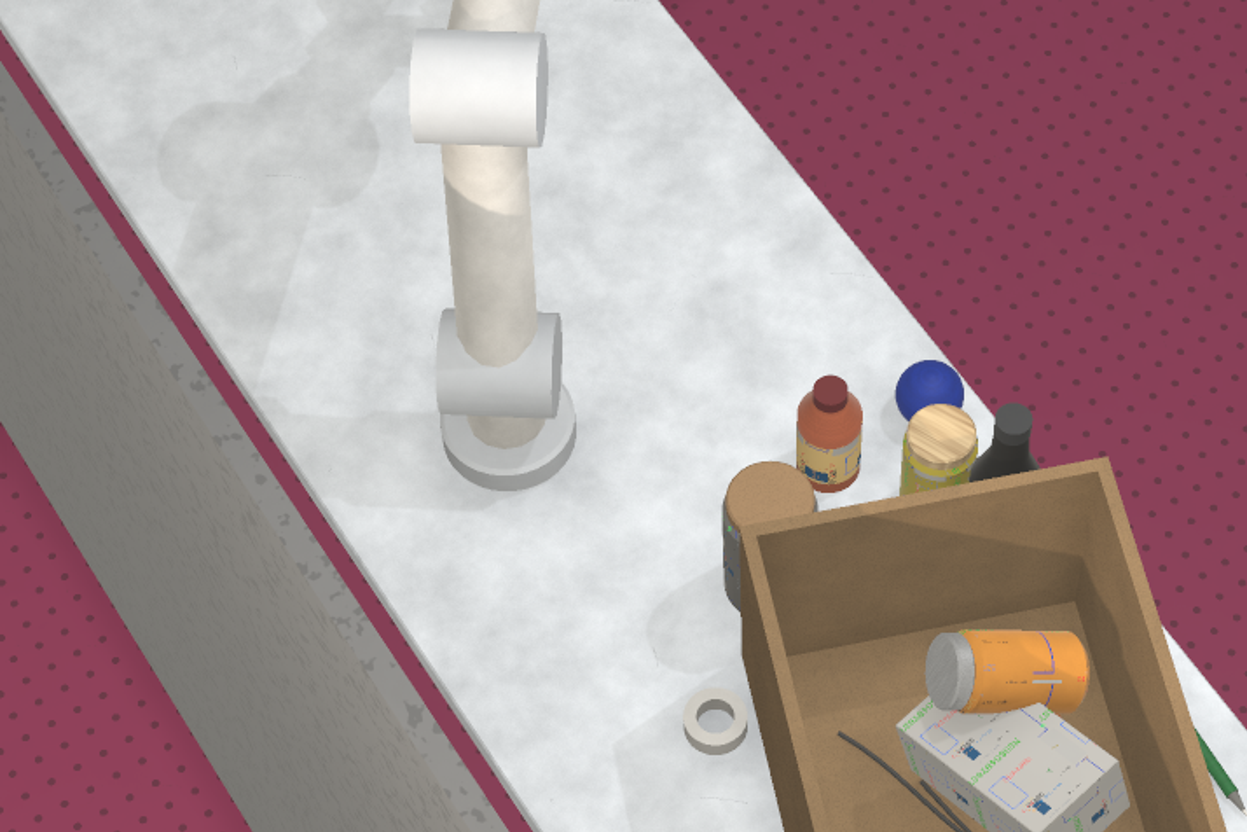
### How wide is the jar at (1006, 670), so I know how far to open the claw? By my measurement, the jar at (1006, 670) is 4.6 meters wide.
4.6 meters can't be right. It looks like about 0.06 meters.

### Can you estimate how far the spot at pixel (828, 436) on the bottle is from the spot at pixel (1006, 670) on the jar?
0.32 meters

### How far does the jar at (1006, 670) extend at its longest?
0.13 meters

